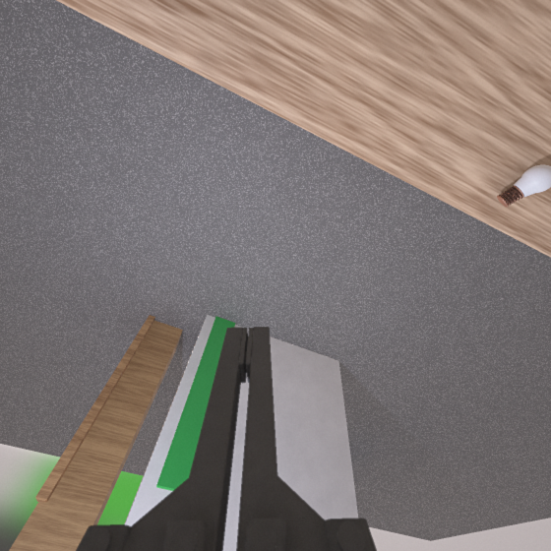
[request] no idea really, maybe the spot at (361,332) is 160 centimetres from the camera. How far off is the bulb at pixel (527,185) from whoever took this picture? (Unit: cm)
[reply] approximately 23.2 centimetres
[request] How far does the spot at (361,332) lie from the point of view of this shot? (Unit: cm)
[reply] approximately 149.3 centimetres
